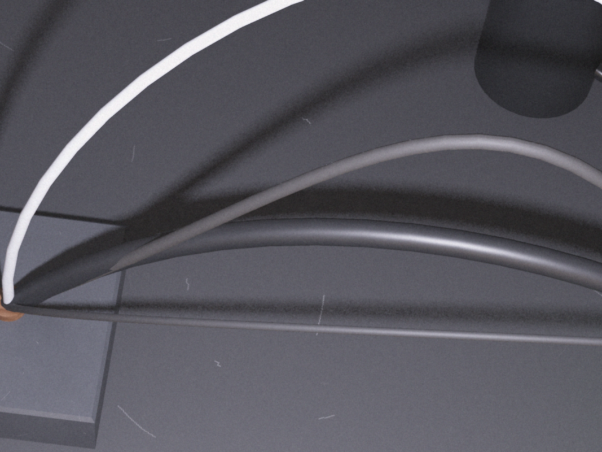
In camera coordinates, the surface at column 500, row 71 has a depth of 1.001 m.
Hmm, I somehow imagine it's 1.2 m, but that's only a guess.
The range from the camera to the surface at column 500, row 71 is 1.001 m.
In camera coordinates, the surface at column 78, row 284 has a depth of 0.836 m.
